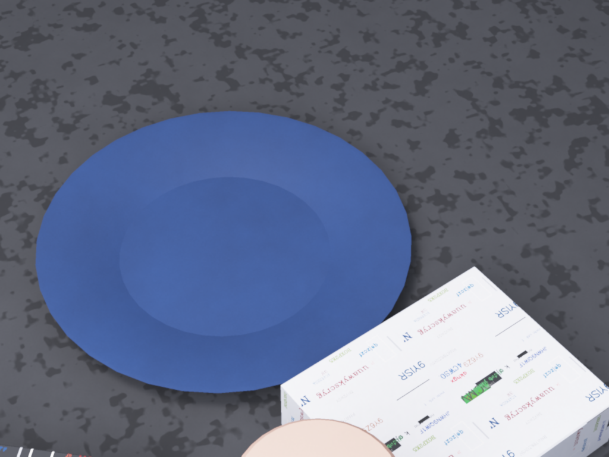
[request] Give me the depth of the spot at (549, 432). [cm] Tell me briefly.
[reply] Somewhere near 59.5 cm.
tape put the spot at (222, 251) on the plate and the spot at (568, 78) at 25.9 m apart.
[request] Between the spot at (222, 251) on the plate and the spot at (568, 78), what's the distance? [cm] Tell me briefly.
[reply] I think there's been a mix-up: it looks like 25.9 cm, not 25.9 m.
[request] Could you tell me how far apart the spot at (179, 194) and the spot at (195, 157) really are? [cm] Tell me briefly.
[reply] Around 2.7 cm, point to point.
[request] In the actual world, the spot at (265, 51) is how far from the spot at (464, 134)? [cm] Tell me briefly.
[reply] It's about 14.5 cm.
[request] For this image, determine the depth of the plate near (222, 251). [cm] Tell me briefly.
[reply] Approximately 71.4 cm.
